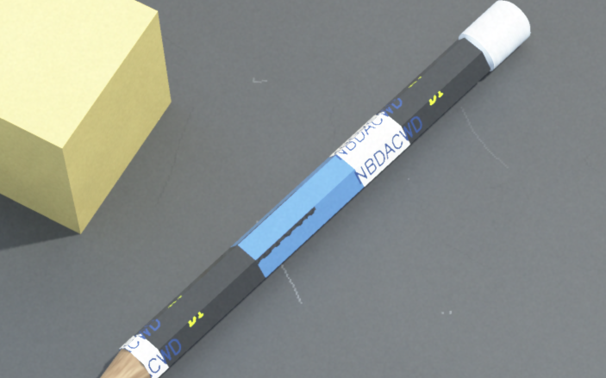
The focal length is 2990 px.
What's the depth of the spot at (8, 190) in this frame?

around 652 millimetres

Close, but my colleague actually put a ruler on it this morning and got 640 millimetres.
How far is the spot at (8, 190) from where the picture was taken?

640 millimetres

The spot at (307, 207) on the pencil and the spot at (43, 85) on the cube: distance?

around 62 millimetres

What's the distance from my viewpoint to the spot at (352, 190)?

around 633 millimetres

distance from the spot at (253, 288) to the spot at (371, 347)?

around 28 millimetres

